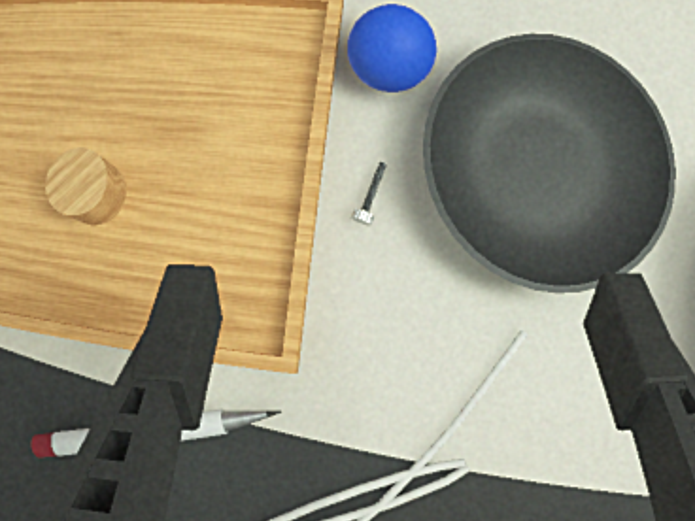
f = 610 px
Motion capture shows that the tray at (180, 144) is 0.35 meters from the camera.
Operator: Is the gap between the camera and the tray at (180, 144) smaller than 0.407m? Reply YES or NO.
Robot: YES.
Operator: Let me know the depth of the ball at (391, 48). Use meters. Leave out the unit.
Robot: 0.309
